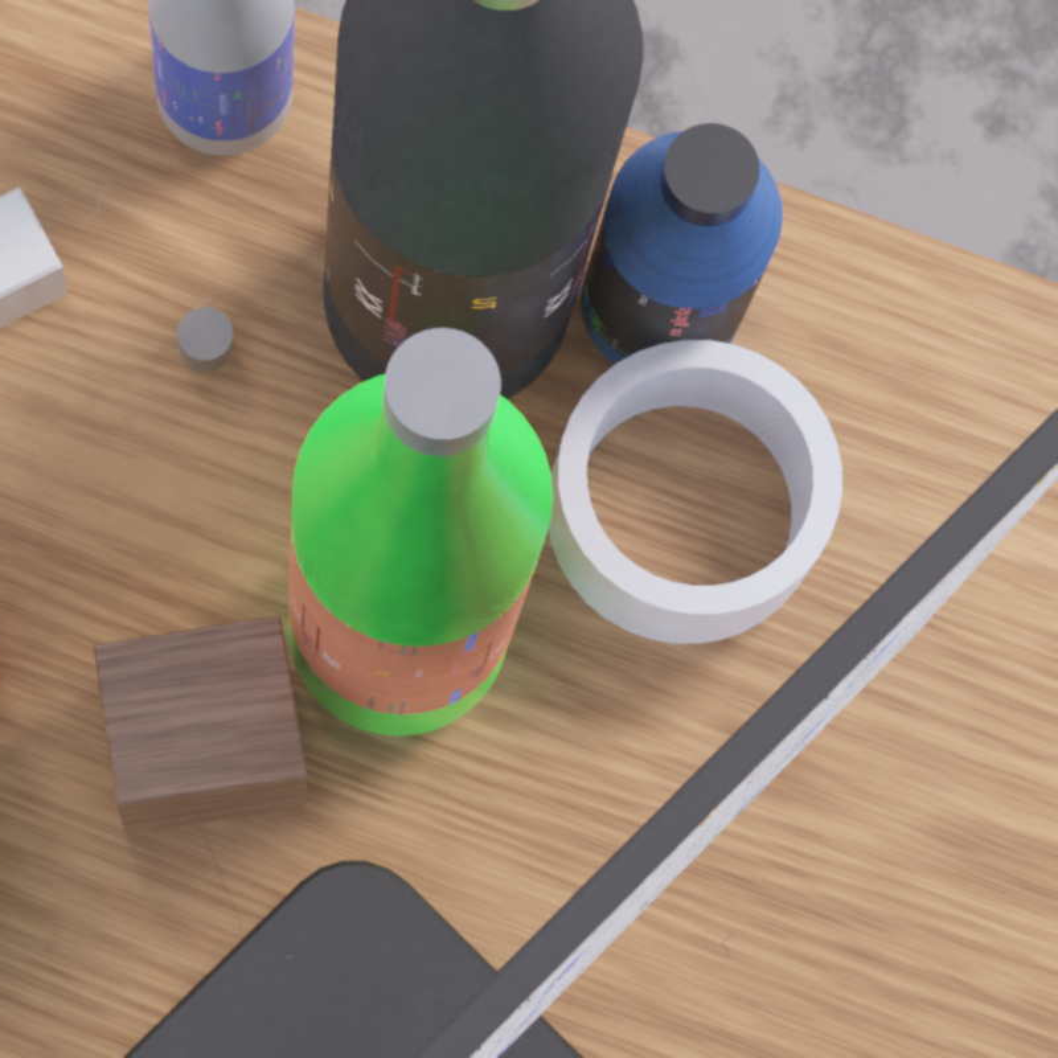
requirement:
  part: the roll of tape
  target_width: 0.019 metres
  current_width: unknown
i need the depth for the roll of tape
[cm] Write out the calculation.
Real span ~ 9.4 cm
Opposite edges: (561, 444), (827, 541)
Span in the image = sqrt((827 - 561)**2 + (541 - 444)**2) = 283 px
Focal length ~ 3350 px
Distance from the camera = focal length * real span / span in the image = 3350 * 9.4 / 283 = 111.3 cm
